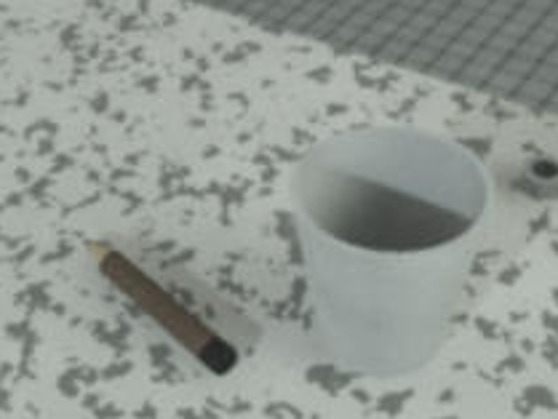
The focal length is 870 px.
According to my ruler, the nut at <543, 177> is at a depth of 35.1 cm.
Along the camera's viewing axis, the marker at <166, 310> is 29.3 cm out.
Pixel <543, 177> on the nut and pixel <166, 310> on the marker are 15.6 cm apart.
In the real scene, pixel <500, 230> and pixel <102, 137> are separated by 16.9 cm, point to point.
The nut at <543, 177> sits 35.1 cm from the camera.
